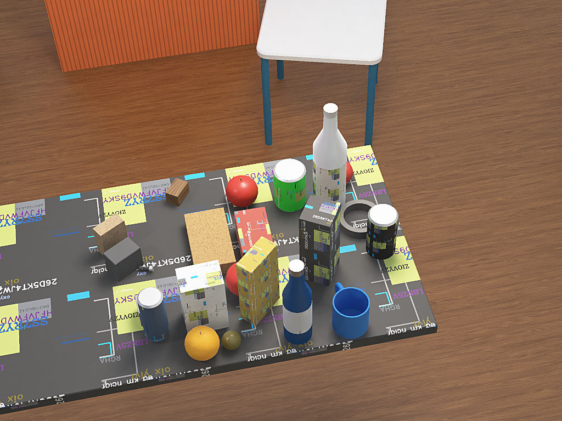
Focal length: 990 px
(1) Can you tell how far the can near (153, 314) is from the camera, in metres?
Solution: 1.99
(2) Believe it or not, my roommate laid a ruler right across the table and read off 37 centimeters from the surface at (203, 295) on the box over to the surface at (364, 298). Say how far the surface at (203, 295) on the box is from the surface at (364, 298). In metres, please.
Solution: 0.37
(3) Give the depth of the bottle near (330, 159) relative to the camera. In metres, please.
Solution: 2.36
